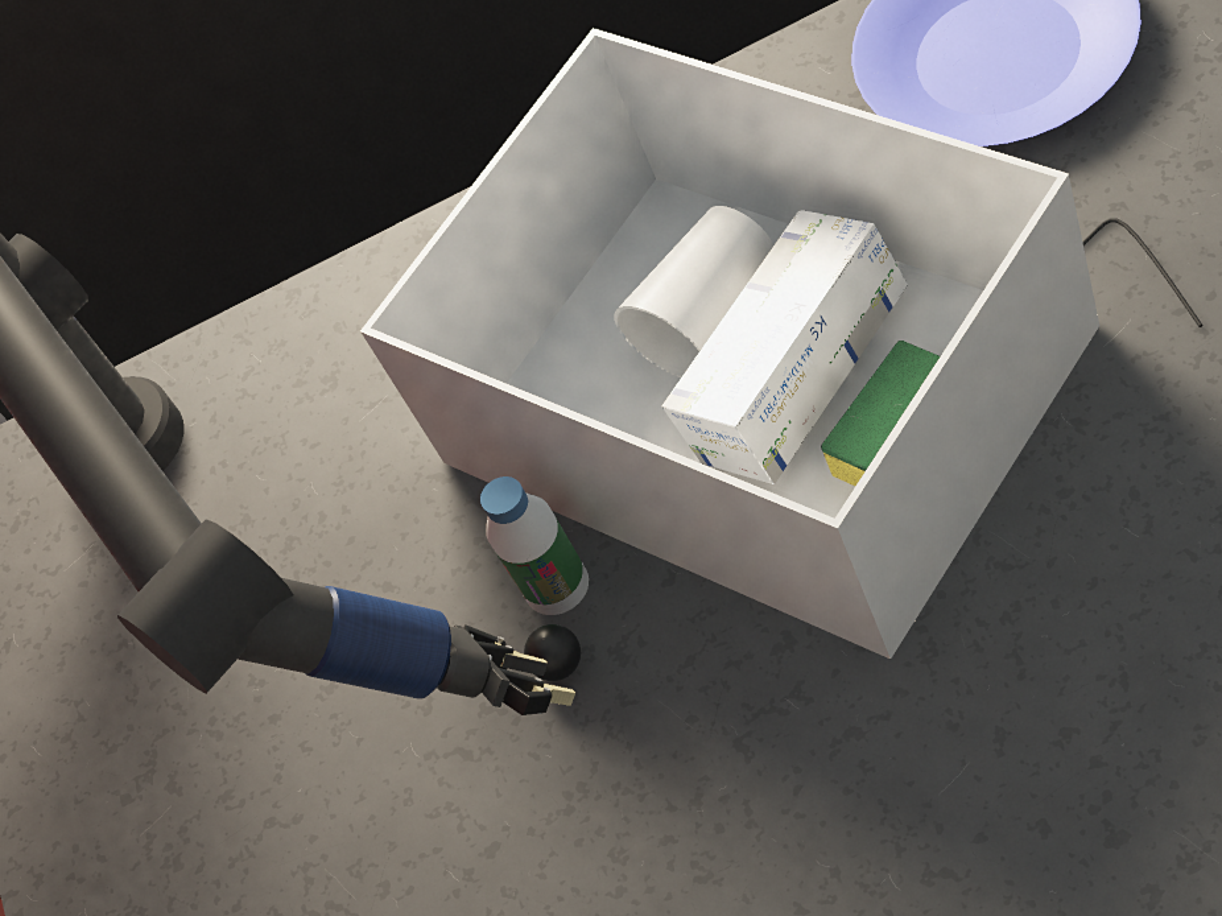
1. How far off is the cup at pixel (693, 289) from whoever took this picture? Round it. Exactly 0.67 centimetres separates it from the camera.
Roughly 171 centimetres. The 0.67 centimetres figure must have the wrong number or unit.
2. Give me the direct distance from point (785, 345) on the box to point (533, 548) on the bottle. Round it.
23 centimetres
